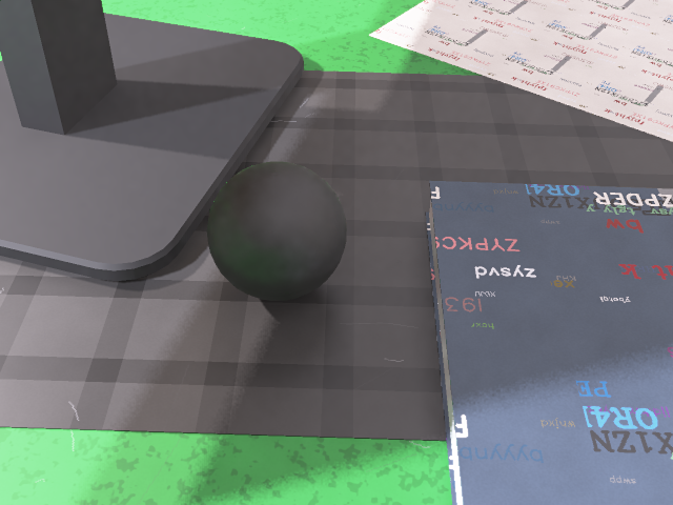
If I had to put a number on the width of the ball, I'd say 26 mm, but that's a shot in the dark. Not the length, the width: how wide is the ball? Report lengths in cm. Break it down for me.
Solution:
Distance ≈ 30.4 cm
Opposite edges: (207, 230), (346, 230)
Size in pixels = 346 - 207 = 139 px
Focal length ≈ 770 px
True size = distance * size in pixels / focal length = 30.4 * 139 / 770 = 5.5 cm
